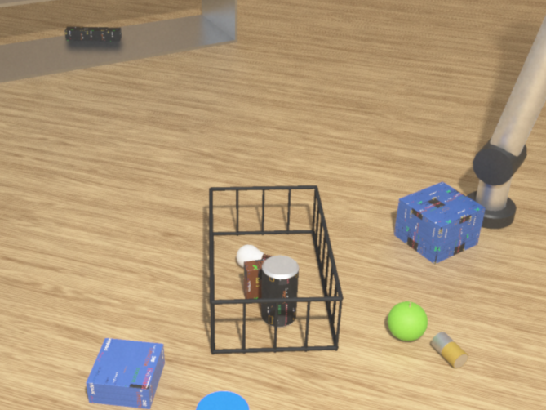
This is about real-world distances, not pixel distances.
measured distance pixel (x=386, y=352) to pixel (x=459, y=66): 1.36 m
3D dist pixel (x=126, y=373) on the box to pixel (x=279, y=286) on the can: 0.3 m
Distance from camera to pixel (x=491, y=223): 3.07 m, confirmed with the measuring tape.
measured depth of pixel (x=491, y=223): 3.07 m
